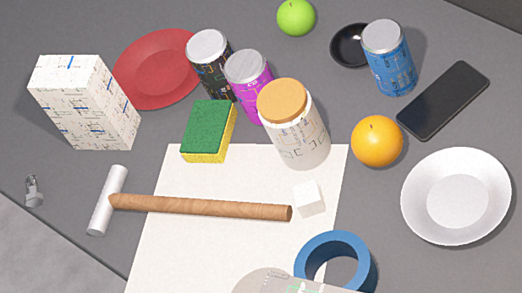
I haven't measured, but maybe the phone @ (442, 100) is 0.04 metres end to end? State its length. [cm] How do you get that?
Depth ≈ 178.6 cm
Edge pixels: (408, 131), (476, 70)
Apparent size = √((476 − 408)² + (131 − 70)²) = 91 px
Focal length ≈ 1170 px
True size = depth × apparent size ÷ focal length = 178.6 × 91 ÷ 1170 = 13.9 cm
